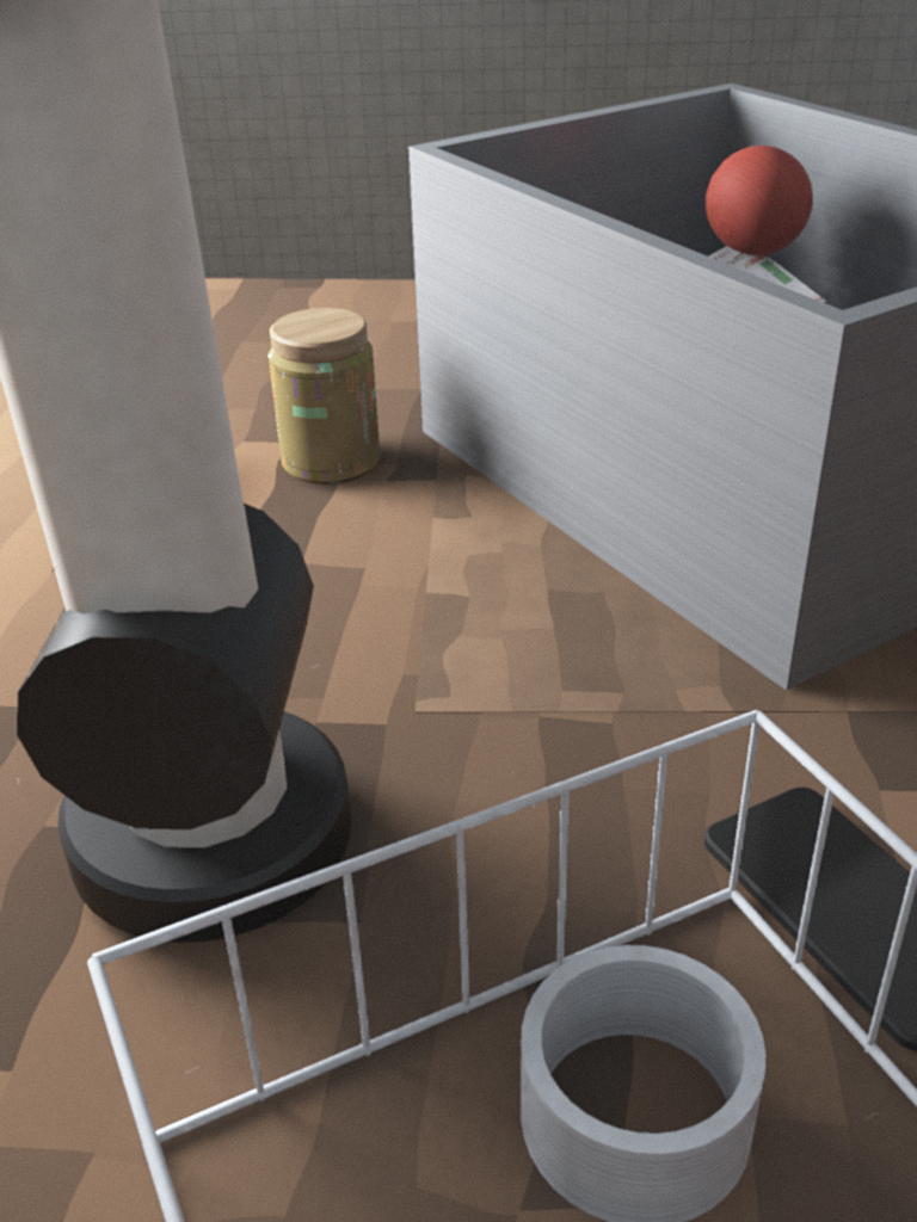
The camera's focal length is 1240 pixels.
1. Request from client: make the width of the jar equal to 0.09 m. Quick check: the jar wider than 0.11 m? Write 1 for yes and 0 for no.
0
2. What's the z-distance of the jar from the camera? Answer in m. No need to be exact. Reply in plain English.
The z-distance from the camera to the jar is 0.88 m.
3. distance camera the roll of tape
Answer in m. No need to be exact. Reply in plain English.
The z-distance from the camera to the roll of tape is 0.51 m.
